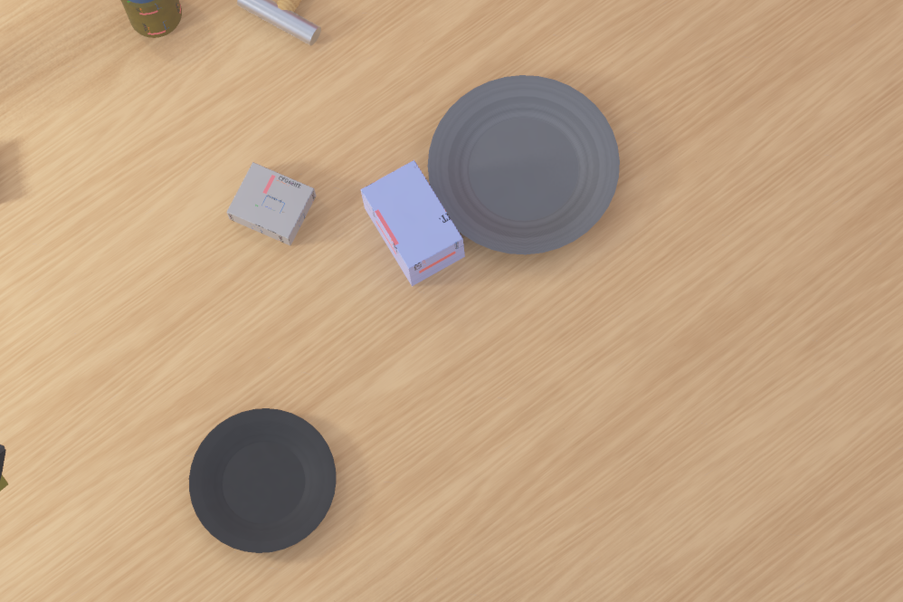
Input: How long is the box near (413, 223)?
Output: ~0.13 m
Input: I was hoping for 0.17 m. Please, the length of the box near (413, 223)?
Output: ~0.13 m
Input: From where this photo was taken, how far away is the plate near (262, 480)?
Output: ~2.63 m
